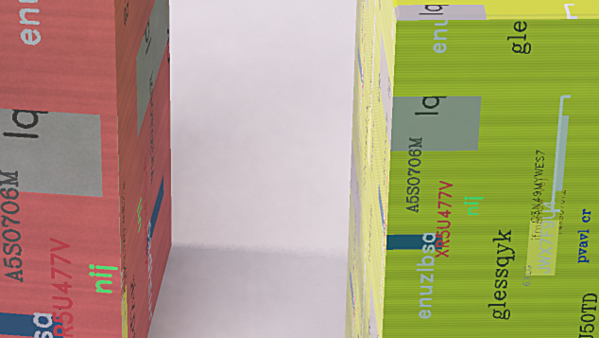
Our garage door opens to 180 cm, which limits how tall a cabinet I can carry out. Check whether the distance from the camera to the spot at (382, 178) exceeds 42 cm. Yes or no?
yes
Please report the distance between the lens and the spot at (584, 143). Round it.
48 cm
